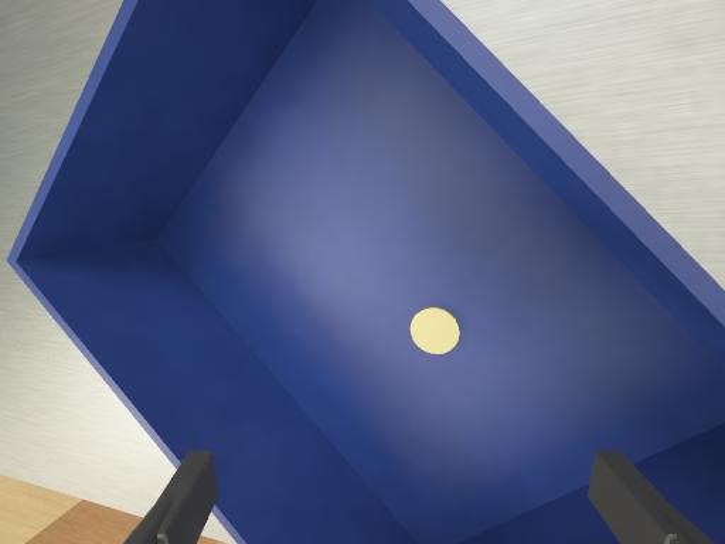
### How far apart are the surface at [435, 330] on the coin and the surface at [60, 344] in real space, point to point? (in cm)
27.5

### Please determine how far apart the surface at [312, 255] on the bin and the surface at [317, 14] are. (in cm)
10.3

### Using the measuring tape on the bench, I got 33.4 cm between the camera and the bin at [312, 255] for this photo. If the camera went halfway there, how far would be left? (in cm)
16.7

